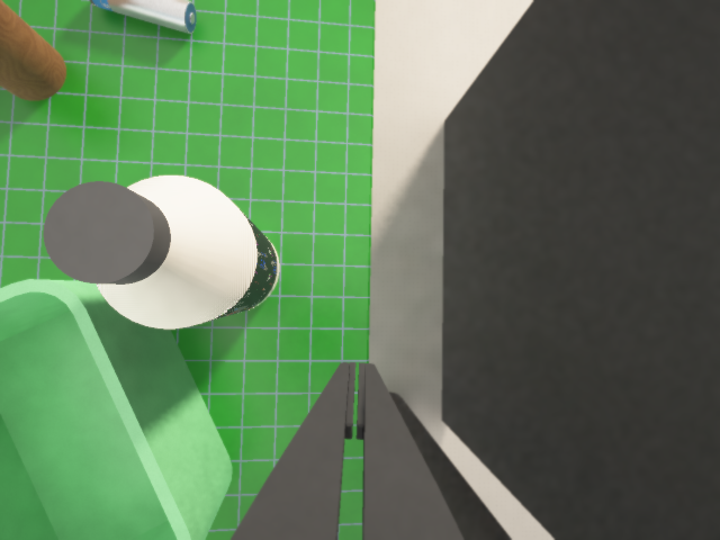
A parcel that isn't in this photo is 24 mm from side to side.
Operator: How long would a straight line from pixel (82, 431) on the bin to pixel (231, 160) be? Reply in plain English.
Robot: I'd say 222 mm.
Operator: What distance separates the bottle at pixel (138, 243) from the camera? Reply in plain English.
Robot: Close to 111 mm.
